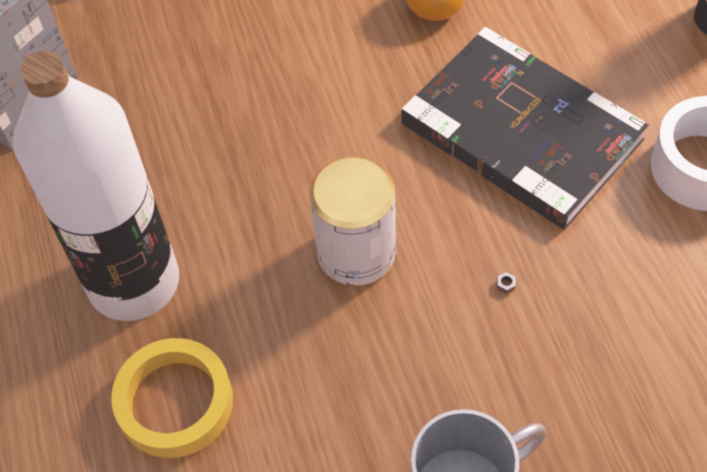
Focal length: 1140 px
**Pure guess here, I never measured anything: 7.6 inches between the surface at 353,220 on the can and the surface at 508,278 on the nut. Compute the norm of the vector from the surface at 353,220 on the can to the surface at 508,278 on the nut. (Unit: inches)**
6.9 inches.

